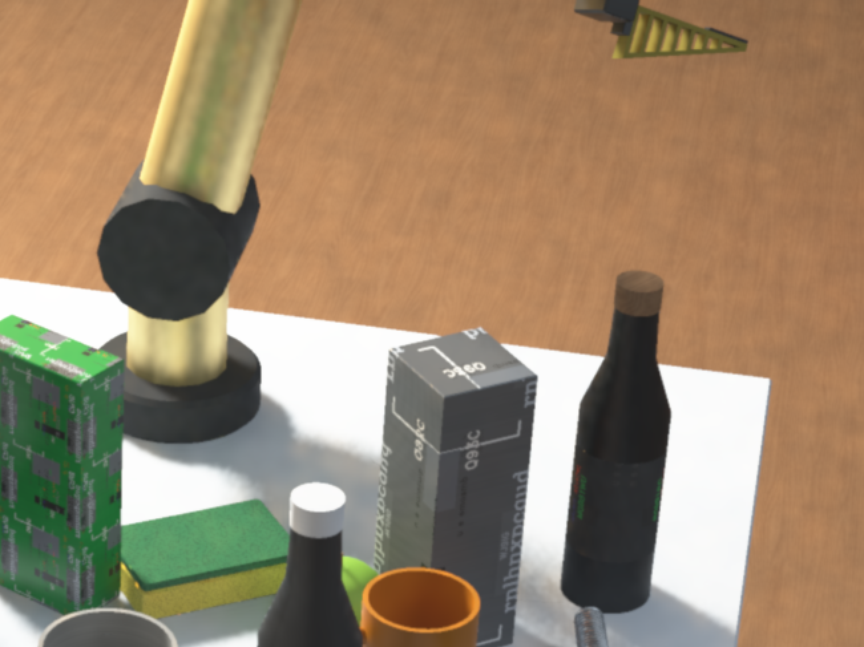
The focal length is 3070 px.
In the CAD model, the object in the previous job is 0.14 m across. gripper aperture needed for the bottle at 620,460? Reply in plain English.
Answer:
The width across the bottle at 620,460 works out to 0.06 m.
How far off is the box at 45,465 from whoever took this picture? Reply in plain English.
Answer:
Measured from the camera, the box at 45,465 is 1.95 m away.
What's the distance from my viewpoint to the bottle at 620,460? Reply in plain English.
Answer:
The bottle at 620,460 sits 1.96 m from the camera.
